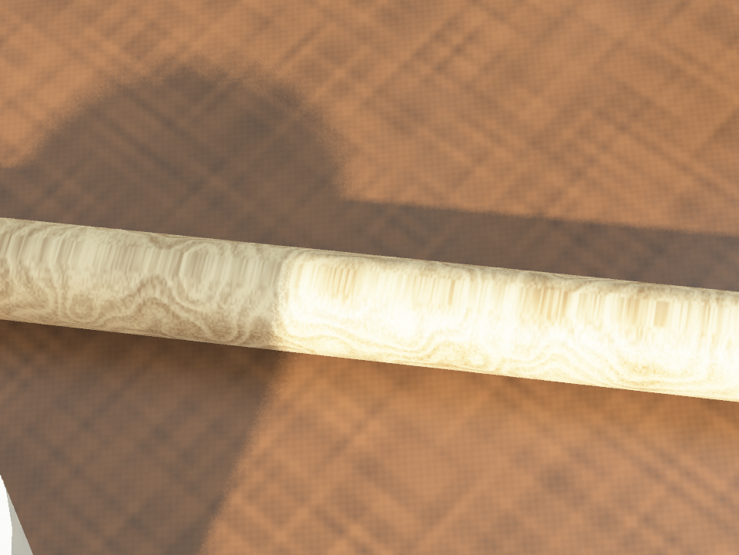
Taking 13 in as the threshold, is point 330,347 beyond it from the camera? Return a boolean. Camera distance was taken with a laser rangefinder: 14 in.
true
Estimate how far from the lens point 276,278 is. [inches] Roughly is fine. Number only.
14
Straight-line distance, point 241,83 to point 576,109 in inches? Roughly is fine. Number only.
3
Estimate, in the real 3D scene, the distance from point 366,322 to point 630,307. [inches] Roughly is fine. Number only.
2
